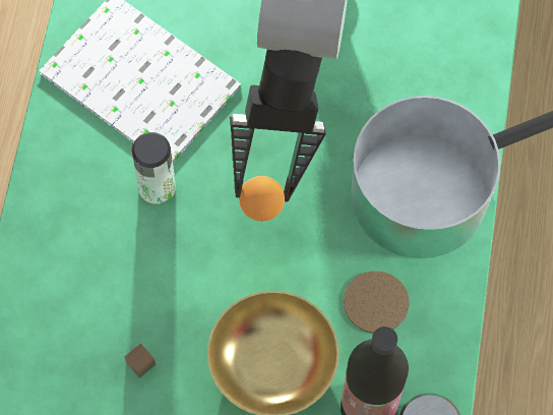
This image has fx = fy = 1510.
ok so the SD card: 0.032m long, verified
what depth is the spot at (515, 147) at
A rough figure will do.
2.9m
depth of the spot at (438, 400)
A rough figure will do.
2m
